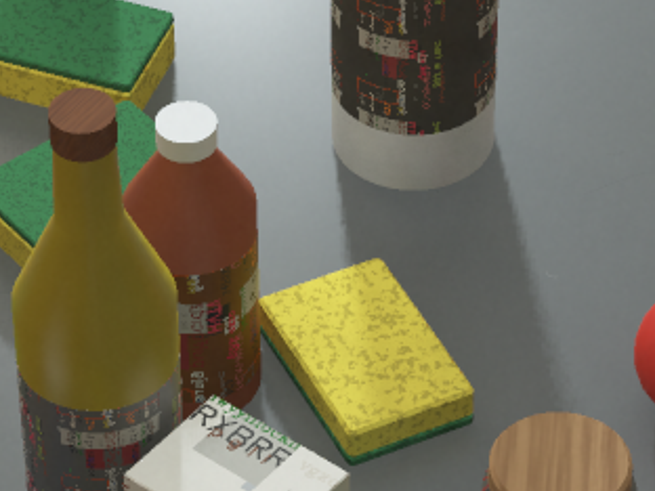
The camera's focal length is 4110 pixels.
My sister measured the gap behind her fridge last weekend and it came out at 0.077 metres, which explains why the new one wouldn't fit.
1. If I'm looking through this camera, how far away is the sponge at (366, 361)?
It's roughly 2.07 metres from the lens.
